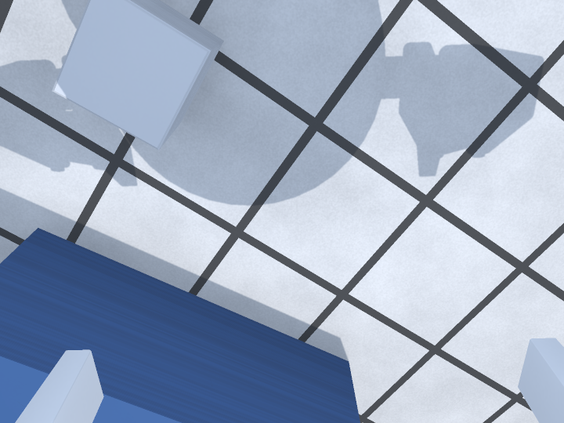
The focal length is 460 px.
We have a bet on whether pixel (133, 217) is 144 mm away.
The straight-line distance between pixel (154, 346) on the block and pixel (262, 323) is 53 mm.
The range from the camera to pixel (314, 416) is 166 mm.
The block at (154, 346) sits 156 mm from the camera.
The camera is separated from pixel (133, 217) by 174 mm.
